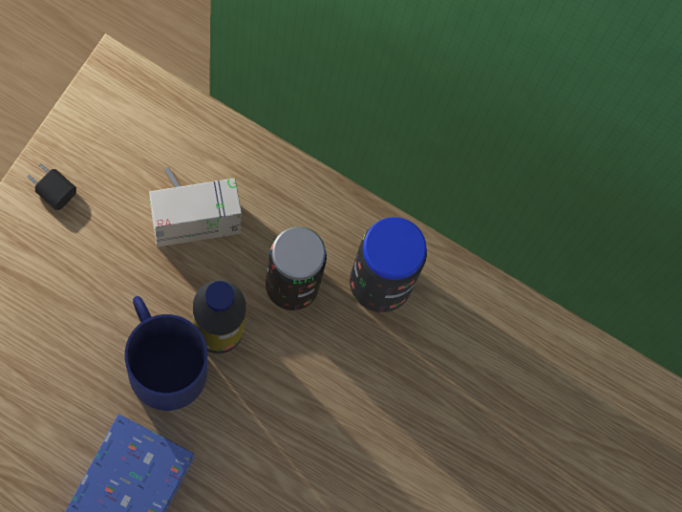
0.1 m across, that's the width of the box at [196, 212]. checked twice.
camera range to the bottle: 1.8 m
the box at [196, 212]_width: 0.1 m
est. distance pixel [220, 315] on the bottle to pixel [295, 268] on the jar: 0.1 m
